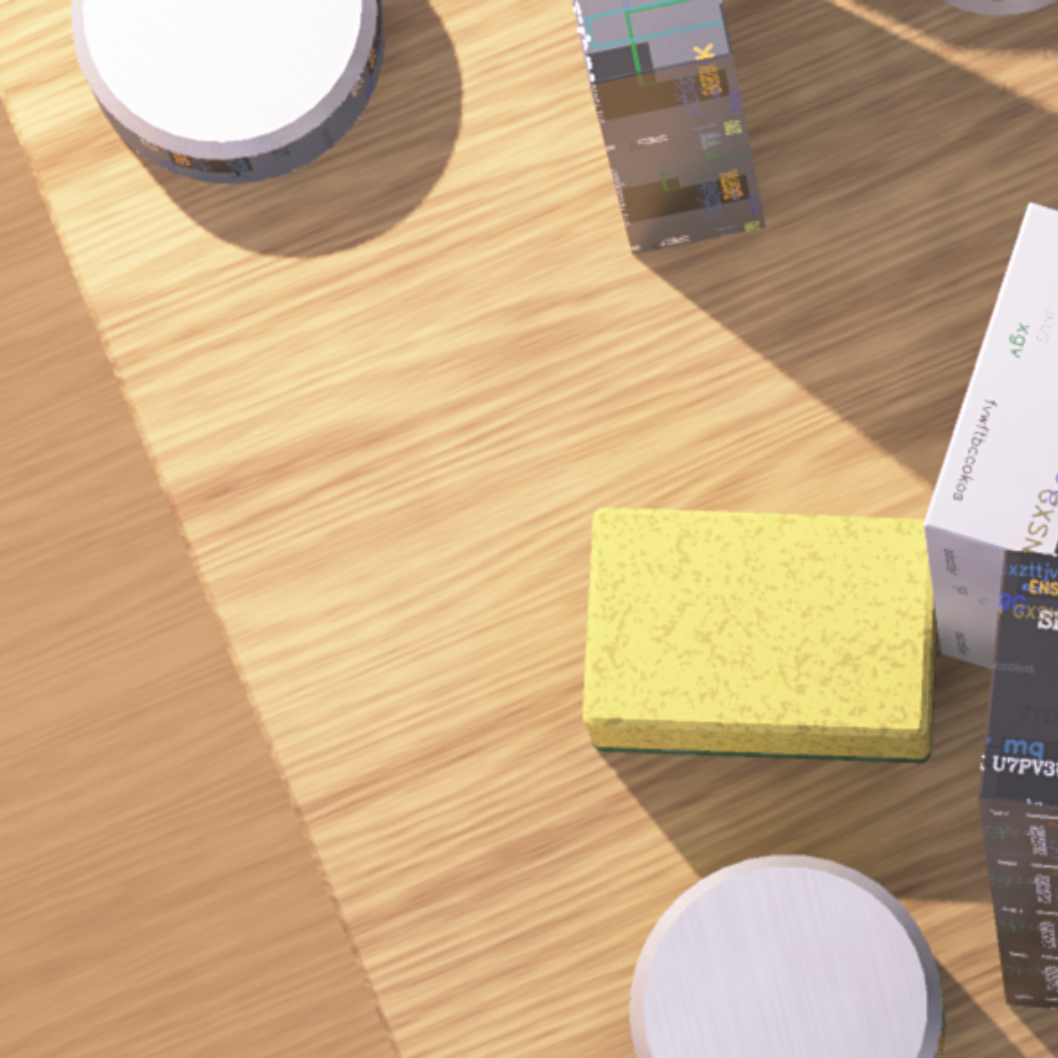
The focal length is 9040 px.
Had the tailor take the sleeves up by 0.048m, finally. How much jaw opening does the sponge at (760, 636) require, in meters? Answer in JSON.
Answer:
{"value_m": 0.07}
